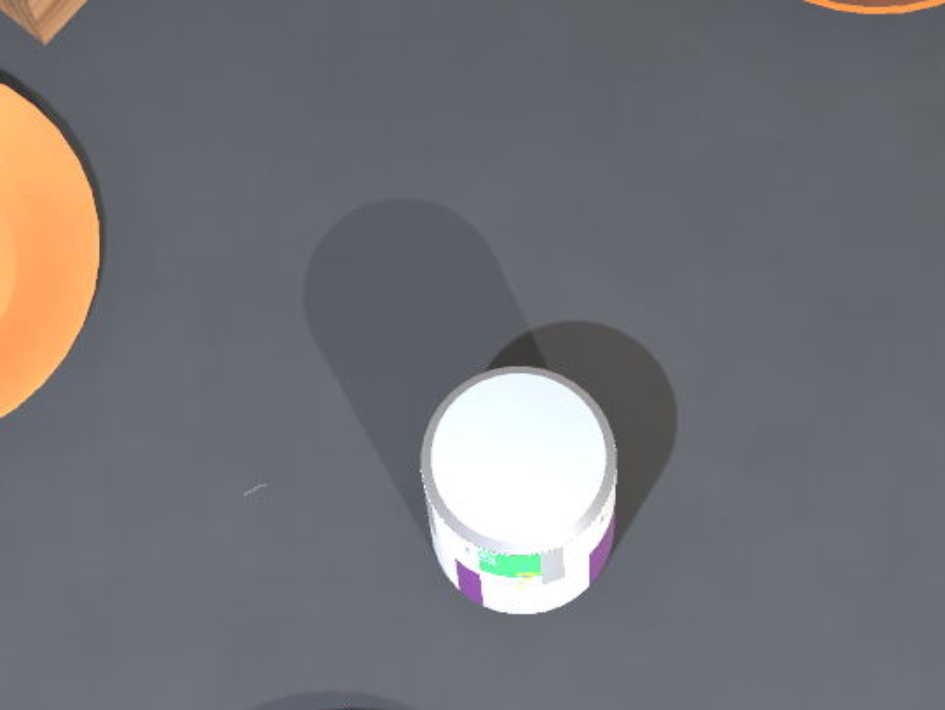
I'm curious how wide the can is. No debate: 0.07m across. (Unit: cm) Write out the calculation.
Real size = 7.0 cm, as given
There's nothing to calculate: the width is 7.0 cm.
